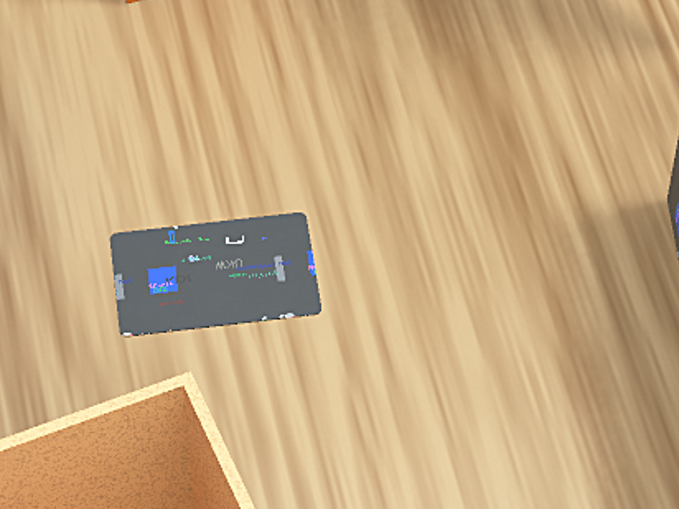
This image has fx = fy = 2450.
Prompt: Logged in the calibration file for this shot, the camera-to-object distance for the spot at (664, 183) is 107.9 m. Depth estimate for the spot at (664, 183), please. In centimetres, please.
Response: It looks closer to 107.9 centimeters, so I'd double-check that 107.9 m.

